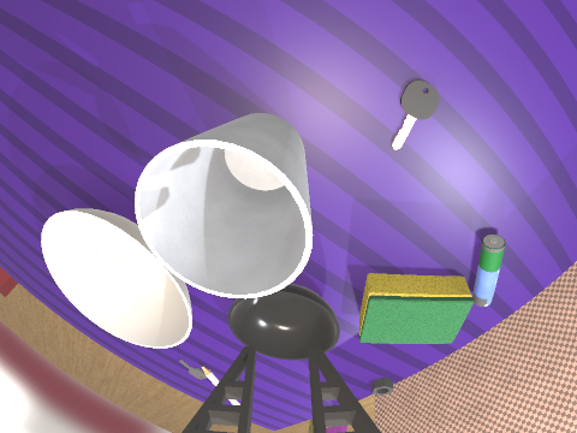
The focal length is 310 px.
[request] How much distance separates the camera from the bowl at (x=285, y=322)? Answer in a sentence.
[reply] The bowl at (x=285, y=322) is at a depth of 31.8 centimetres.
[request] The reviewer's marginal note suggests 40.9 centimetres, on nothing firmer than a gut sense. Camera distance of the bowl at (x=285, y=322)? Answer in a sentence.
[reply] The distance between the lens and the bowl at (x=285, y=322) is 31.8 centimetres.
